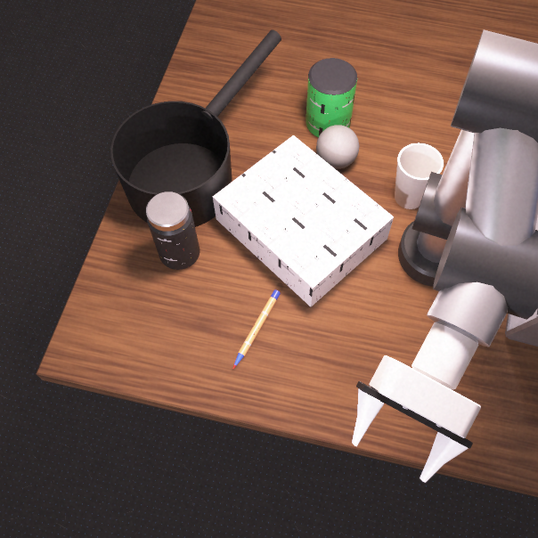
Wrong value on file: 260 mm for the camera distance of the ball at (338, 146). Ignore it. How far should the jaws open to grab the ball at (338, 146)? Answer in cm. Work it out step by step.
Distance ≈ 96.1 cm
Edges: (322, 132), (355, 159)
Apparent size = √((355 − 322)² + (159 − 132)²) = 43 px
Focal length ≈ 630 px
Real size = distance × apparent size ÷ focal length = 96.1 × 43 ÷ 630 = 6.6 cm
